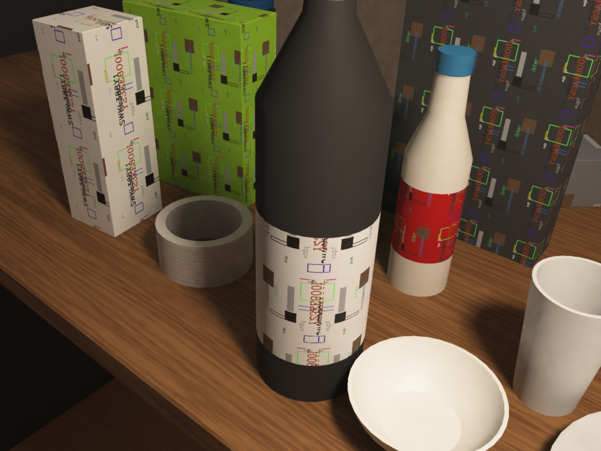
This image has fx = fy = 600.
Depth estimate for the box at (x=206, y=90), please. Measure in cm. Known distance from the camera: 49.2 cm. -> 49.2 cm
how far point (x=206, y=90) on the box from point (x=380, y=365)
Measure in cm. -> 26.6 cm
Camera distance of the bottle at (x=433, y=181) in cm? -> 39 cm
